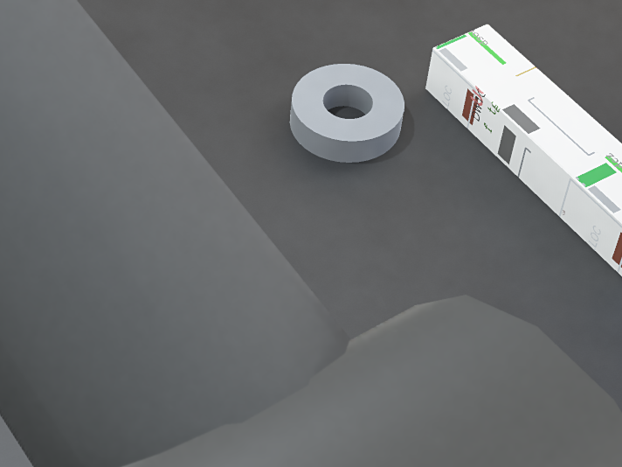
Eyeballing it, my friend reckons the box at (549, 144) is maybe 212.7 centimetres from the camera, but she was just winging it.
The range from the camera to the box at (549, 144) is 100.3 centimetres.
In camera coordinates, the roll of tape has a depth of 103.8 centimetres.
